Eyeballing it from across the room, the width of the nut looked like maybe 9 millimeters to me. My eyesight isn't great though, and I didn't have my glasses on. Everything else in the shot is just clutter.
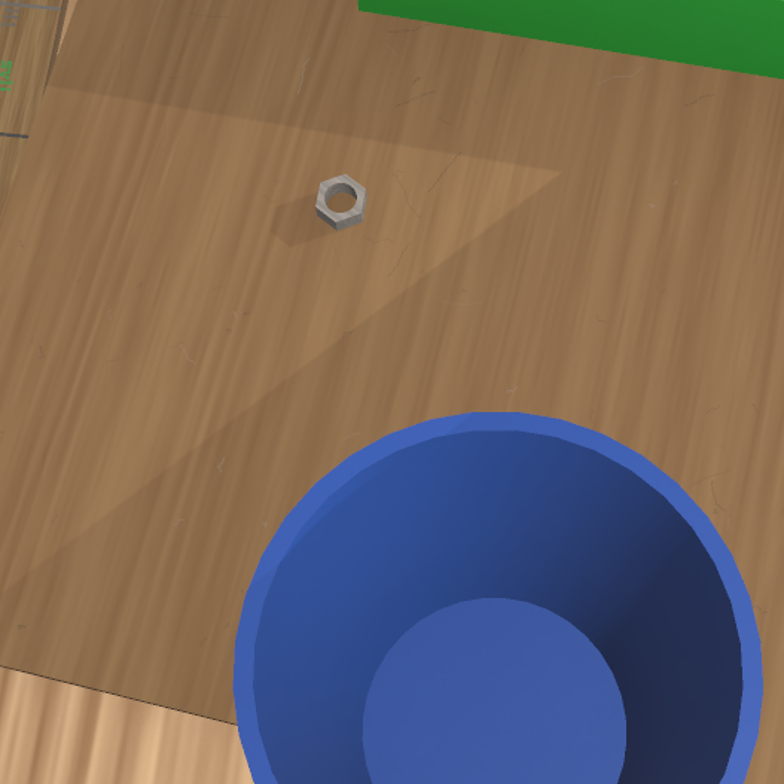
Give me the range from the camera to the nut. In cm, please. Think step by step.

Physical size ≈ 1.1 cm
Edge pixels: (317, 197), (365, 207)
Size in the image = √((365 − 317)² + (207 − 197)²) = 49 px
Focal length ≈ 1840 px
Depth = focal length × physical size / size in the image = 1840 × 1.1 / 49 = 41.3 cm
